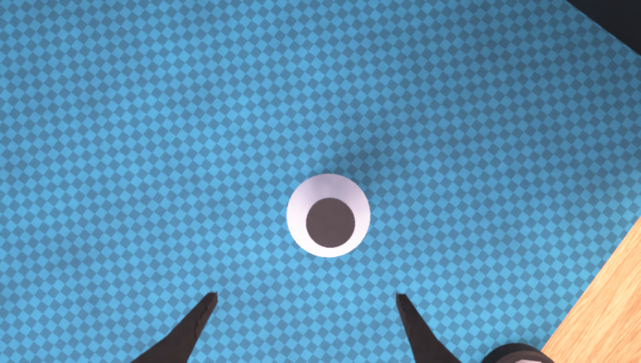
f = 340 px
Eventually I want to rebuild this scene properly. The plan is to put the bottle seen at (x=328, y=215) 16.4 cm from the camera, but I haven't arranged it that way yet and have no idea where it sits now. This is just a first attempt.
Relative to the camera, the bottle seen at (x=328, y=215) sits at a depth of 20.3 cm.
